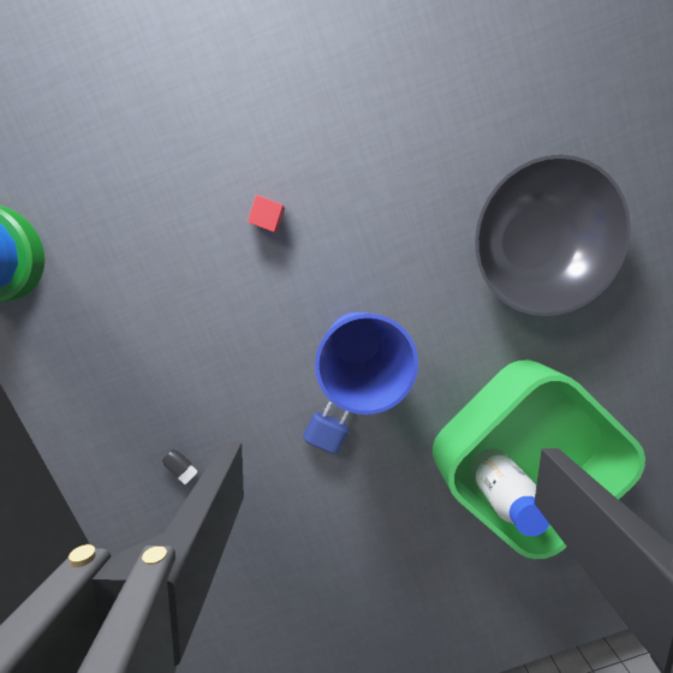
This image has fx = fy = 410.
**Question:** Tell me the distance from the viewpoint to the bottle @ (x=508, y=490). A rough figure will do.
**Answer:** 36 centimetres

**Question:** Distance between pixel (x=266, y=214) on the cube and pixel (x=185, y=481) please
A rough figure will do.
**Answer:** 28 centimetres

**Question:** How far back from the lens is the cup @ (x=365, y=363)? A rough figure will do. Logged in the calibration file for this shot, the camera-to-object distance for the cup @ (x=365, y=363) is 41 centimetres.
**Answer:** 41 centimetres

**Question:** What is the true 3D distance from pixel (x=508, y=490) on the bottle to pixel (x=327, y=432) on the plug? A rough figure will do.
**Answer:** 18 centimetres

